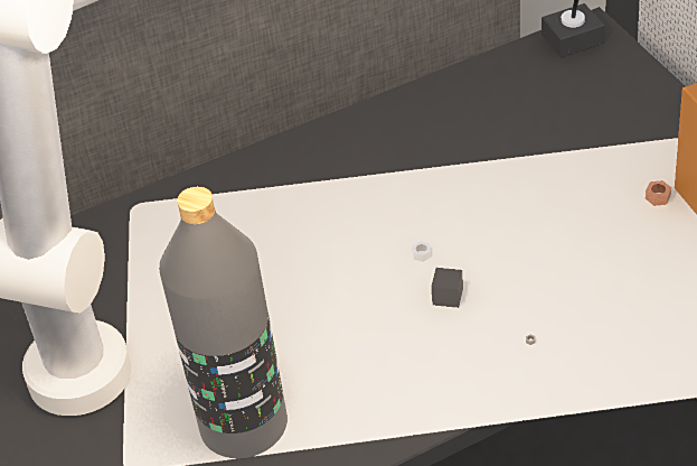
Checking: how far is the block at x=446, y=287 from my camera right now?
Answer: Approx. 1.62 meters
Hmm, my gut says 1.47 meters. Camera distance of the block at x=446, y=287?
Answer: Approx. 1.62 meters
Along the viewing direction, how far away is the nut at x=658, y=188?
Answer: Approx. 1.72 meters
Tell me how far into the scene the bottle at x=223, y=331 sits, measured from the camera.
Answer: Approx. 1.39 meters
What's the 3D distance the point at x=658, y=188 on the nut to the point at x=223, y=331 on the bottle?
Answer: Approx. 0.59 meters
